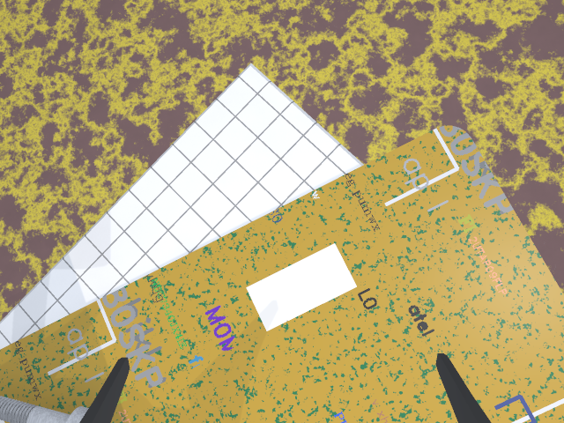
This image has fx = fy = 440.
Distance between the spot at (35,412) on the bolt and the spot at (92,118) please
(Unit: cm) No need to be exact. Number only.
107
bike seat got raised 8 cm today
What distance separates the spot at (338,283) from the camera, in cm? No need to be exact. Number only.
25
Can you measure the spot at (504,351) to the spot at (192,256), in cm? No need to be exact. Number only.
18
